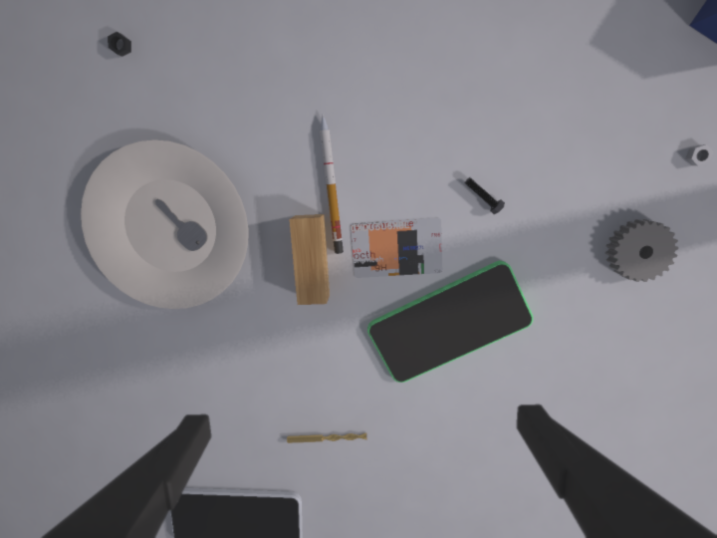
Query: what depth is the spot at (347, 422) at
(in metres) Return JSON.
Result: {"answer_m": 0.46}
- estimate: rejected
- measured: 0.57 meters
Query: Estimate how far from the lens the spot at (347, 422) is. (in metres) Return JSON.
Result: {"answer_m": 0.57}
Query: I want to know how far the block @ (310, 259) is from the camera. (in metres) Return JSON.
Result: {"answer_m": 0.482}
